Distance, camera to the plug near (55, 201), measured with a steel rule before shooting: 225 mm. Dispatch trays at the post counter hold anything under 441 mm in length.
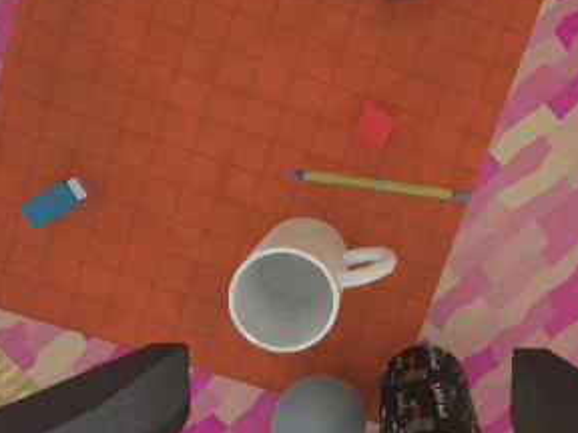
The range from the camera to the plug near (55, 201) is 225 mm.
